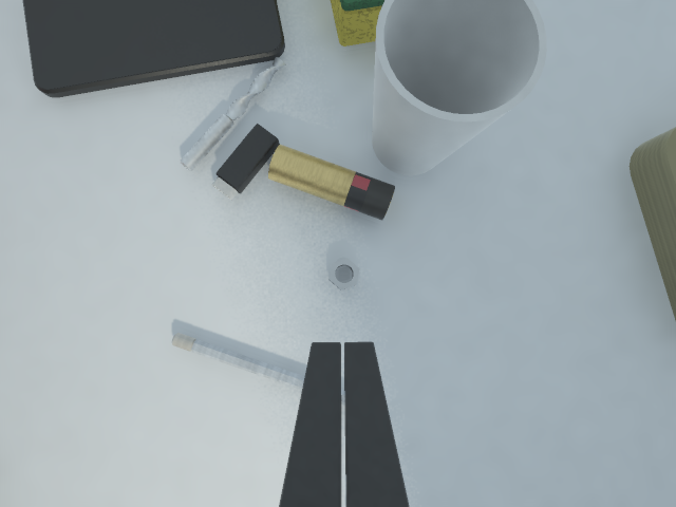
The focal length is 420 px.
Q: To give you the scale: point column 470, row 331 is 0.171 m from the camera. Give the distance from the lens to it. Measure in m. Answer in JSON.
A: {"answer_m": 0.171}
